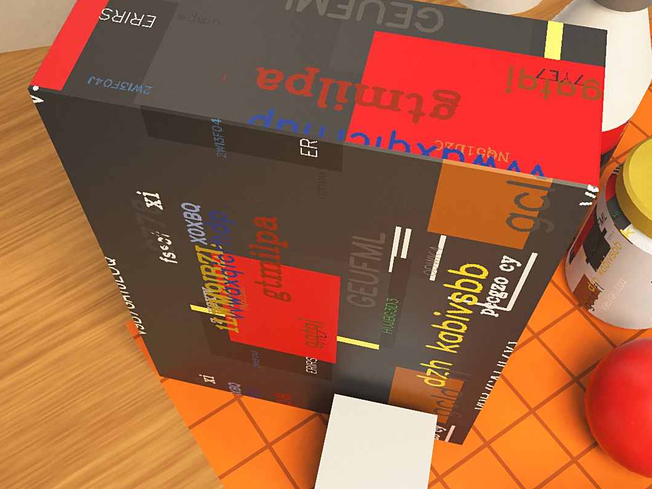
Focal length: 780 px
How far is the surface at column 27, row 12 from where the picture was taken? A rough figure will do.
21 inches
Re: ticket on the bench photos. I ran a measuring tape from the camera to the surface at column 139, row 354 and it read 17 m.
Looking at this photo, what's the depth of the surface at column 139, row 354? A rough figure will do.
That 17 m doesn't fit this picture. I'd estimate 17 inches.
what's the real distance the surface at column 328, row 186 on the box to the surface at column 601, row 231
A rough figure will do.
8 inches
